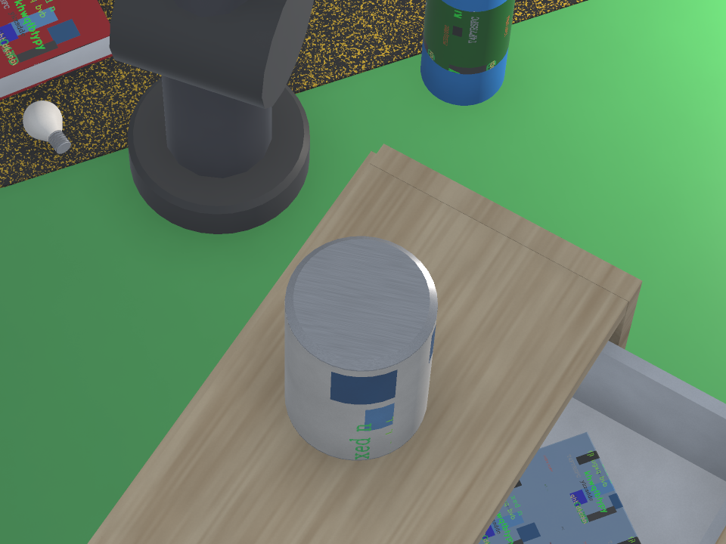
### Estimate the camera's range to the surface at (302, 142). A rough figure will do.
Approx. 1.7 meters.

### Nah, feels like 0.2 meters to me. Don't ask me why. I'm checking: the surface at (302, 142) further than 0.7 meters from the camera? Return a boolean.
True

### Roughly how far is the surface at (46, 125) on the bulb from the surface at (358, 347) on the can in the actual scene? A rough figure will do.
Approx. 0.6 meters.

